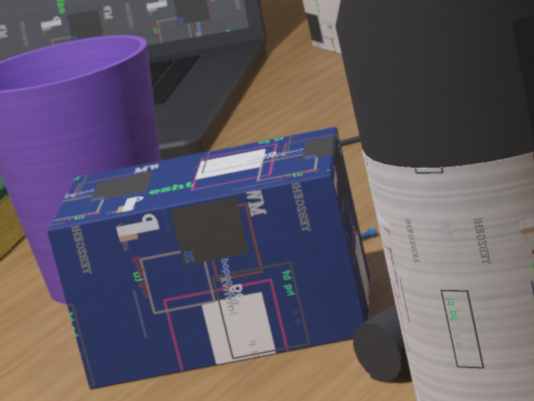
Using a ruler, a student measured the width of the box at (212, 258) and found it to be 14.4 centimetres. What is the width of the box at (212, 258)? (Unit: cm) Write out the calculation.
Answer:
Actual size ≈ 14.4 cm (your figure)
Answer: 14.4 cm
